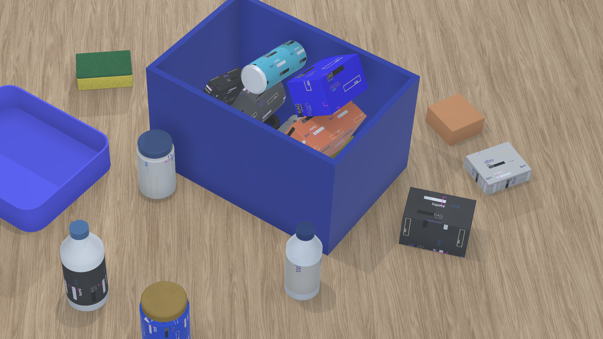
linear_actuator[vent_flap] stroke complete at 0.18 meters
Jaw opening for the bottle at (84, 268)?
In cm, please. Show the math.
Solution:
Depth: about 196.0 cm
Edge pixels: (62, 268), (105, 262)
Apparent size = sqrt((105 - 62)^2 + (268 - 262)^2) = 43 px
Focal length: about 1260 px
Real size = depth * apparent size / focal length = 196.0 * 43 / 1260 = 6.7 cm
